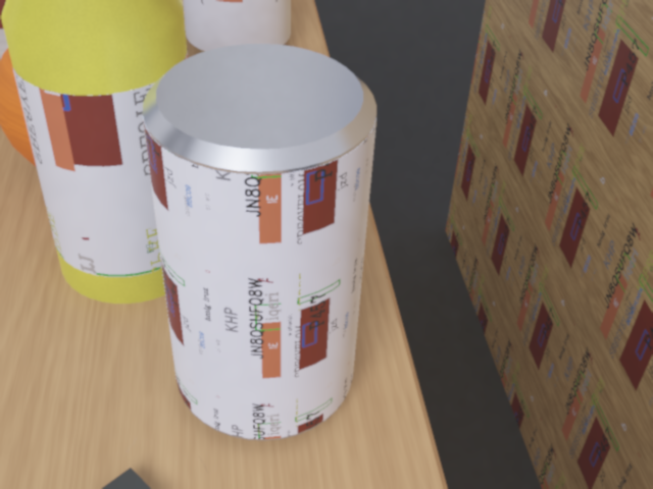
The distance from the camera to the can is 0.22 metres.
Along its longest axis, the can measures 0.13 metres.
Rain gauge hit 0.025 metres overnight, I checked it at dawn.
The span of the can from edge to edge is 0.06 metres.
